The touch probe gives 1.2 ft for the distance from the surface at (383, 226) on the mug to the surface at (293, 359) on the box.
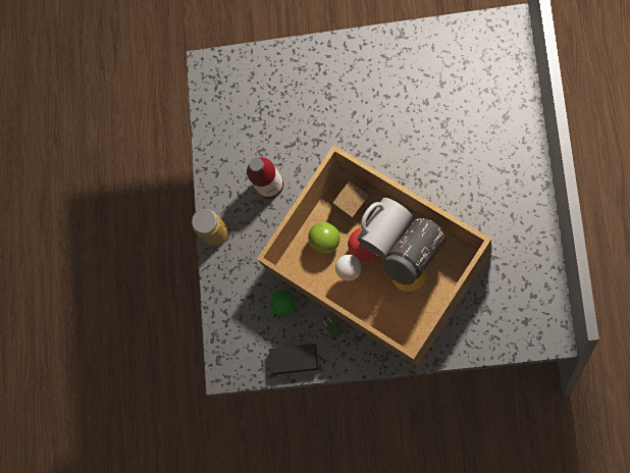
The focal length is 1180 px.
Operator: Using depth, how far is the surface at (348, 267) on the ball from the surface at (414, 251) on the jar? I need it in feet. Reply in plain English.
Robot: 0.5 ft
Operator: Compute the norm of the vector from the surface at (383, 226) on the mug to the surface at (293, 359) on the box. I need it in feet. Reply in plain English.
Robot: Straight line: 1.2 ft.
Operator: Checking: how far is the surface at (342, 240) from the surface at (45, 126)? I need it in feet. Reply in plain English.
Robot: It comes to 4.4 ft.
